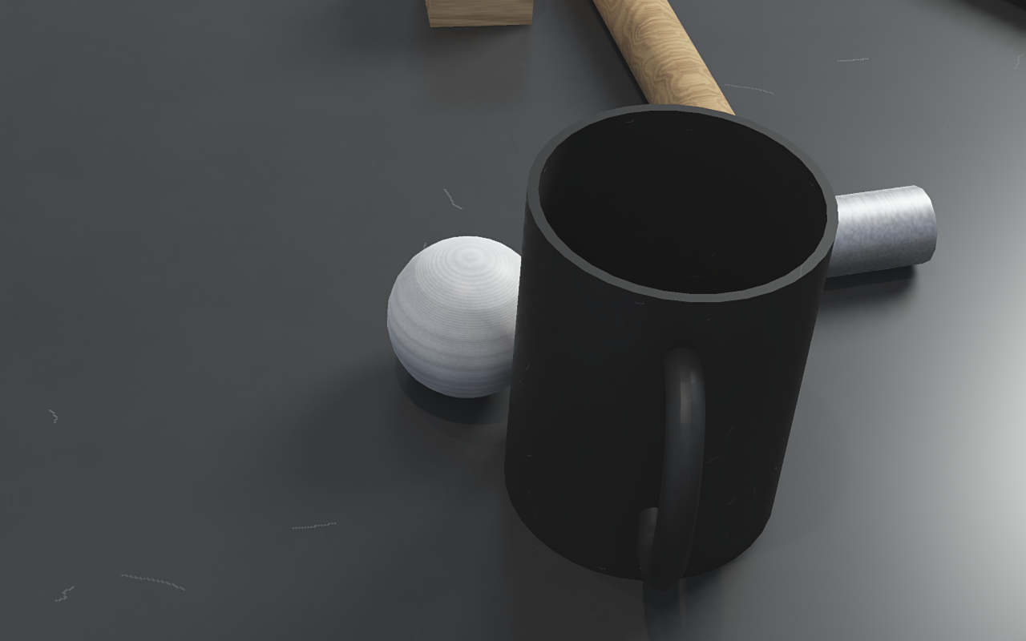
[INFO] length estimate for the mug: 13.5 centimetres
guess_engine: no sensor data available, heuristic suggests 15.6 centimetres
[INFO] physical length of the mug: 13.5 centimetres
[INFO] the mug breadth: 7.9 centimetres
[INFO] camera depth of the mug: 47 centimetres
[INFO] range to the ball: 54.8 centimetres
